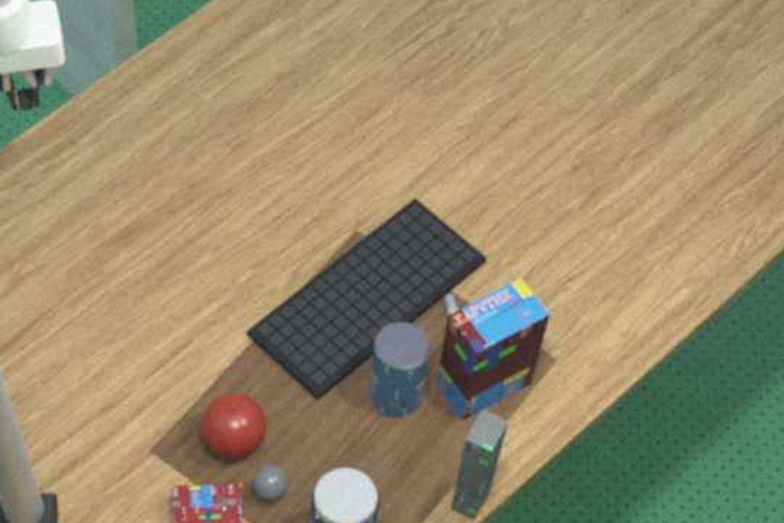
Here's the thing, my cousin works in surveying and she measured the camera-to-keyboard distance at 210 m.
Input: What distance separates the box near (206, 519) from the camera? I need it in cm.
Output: ~194 cm
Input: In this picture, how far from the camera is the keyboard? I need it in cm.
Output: About 210 cm, going by the photo. Is 210 m a typo?
